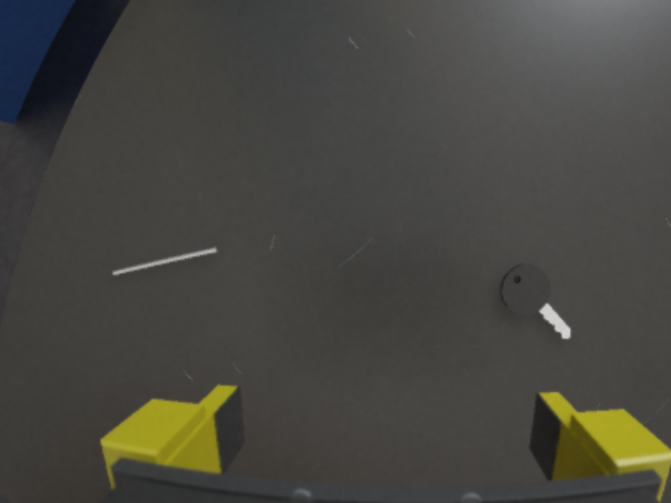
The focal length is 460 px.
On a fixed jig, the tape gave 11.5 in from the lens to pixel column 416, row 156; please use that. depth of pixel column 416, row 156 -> In camera coordinates, pixel column 416, row 156 has a depth of 11.5 in.
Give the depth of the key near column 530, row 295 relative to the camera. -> In camera coordinates, the key near column 530, row 295 has a depth of 11.1 in.
